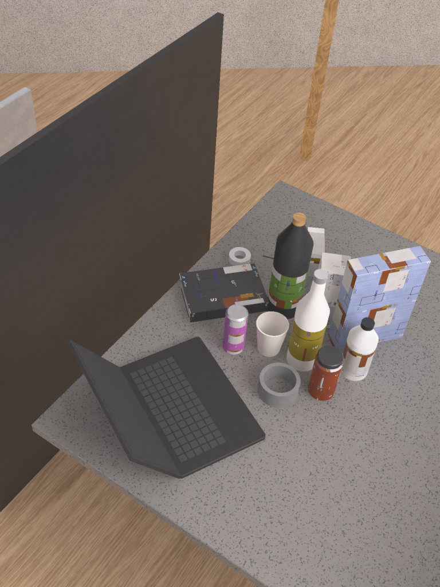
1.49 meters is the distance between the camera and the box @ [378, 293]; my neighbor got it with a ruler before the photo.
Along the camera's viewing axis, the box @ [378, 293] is 1.49 meters out.
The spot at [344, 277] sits 1.48 meters from the camera.
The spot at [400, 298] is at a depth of 1.53 meters.
